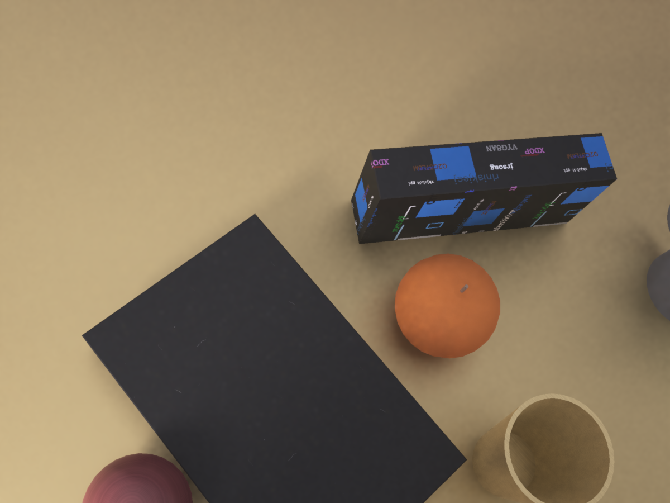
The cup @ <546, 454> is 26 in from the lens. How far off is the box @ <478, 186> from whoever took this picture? 25.9 in
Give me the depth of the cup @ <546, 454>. 26 in
